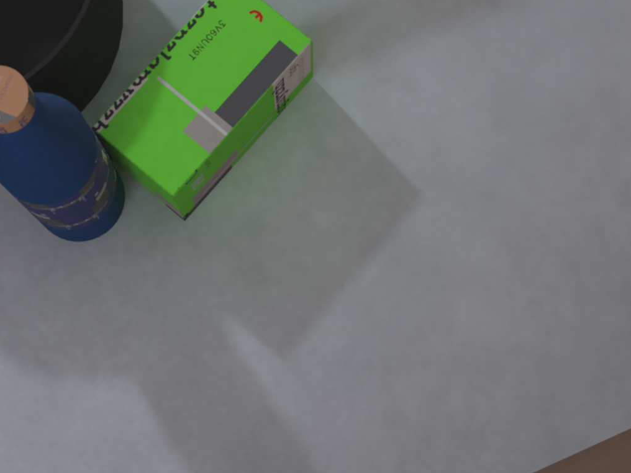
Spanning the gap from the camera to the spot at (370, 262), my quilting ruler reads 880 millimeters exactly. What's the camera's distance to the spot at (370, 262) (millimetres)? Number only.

880

